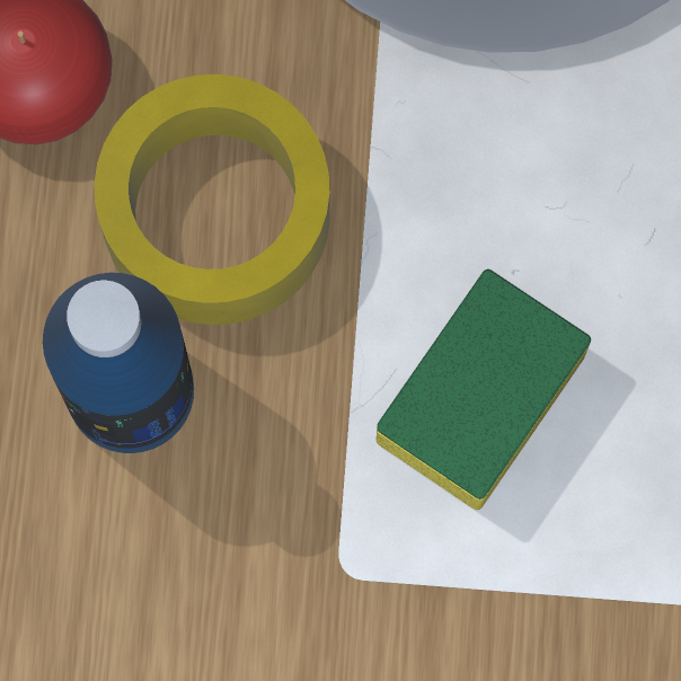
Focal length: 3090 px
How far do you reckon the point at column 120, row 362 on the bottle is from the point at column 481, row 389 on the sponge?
Approximately 0.19 m
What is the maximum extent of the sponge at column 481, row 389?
Approximately 0.09 m
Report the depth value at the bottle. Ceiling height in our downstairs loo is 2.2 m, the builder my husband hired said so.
Approximately 1.3 m
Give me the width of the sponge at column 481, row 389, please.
Approximately 0.06 m
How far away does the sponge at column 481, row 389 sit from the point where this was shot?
Approximately 1.4 m
